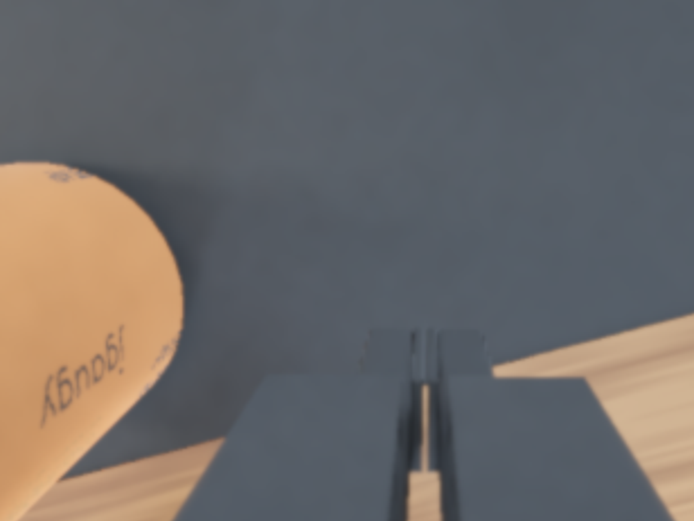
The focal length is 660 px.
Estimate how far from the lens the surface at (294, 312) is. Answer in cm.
17.1 centimeters.
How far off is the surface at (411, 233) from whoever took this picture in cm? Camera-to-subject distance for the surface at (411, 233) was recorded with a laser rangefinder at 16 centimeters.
16 centimeters.
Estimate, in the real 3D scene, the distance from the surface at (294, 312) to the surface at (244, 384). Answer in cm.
2.4 centimeters.
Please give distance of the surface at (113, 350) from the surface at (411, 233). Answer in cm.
7.1 centimeters.
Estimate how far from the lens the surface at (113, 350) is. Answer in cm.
13.1 centimeters.
